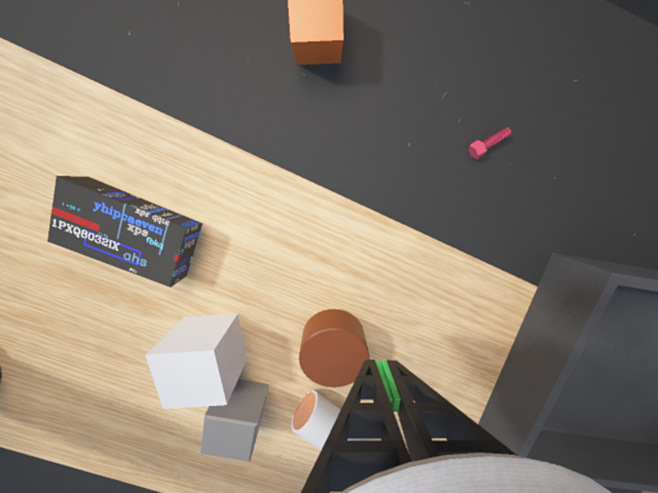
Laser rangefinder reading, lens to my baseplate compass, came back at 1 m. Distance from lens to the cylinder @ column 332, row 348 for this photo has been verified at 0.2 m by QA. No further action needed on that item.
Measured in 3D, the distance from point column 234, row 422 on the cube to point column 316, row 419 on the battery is 0.069 m.
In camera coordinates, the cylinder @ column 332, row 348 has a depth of 0.2 m.
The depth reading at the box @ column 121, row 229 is 0.18 m.
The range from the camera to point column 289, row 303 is 0.224 m.
